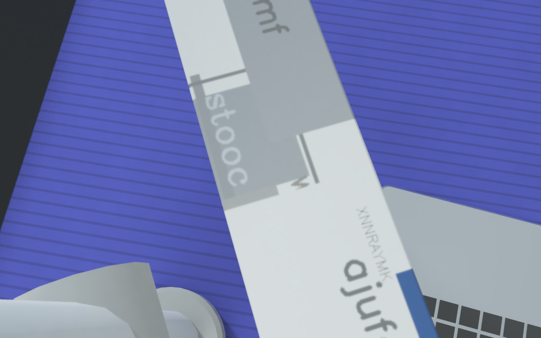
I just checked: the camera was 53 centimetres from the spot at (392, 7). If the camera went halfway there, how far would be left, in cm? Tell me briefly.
That comes to 26.5 cm.
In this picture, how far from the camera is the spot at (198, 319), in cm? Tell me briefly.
The depth of the spot at (198, 319) is 40.1 cm.
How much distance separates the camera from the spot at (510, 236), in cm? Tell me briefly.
The spot at (510, 236) has a depth from the camera of 44.6 cm.
